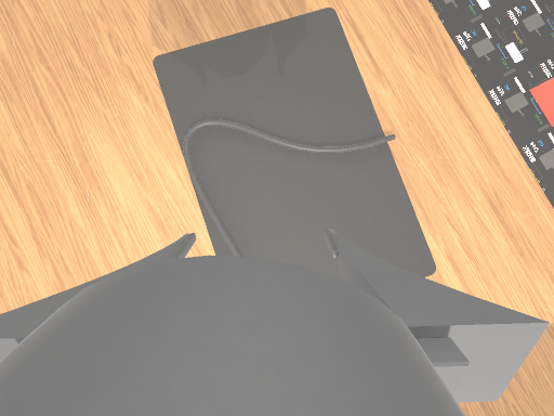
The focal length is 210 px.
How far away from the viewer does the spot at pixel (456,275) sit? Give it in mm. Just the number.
238
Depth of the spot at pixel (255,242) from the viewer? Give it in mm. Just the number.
231
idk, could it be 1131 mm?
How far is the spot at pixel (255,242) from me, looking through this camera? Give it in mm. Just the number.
231
